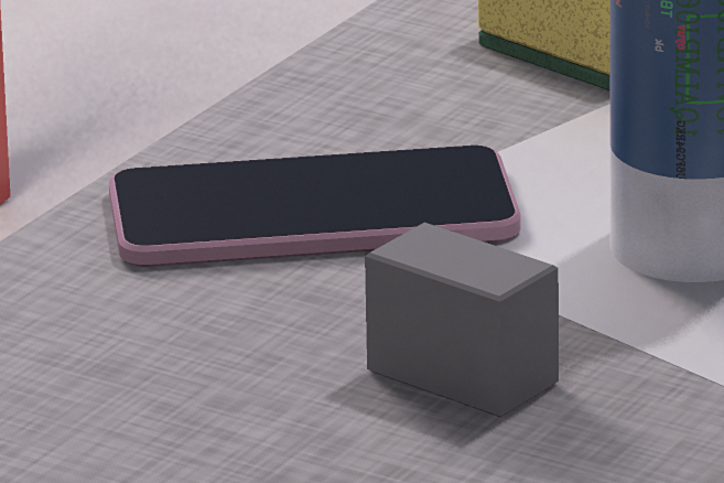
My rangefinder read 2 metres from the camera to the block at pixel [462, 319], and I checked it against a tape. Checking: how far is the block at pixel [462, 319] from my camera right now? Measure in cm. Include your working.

Depth = 200.0 cm (as stated)
There's nothing to calculate: the depth is 200.0 cm.
